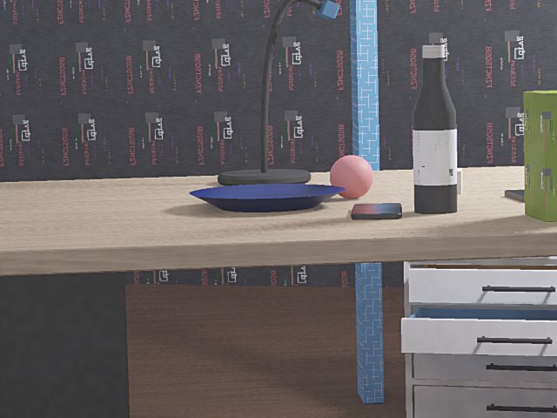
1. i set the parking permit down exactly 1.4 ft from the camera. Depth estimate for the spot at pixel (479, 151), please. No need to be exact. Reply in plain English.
It's about 18 ft away.
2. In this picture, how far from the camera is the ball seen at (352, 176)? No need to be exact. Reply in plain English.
Its depth is about 8 ft.
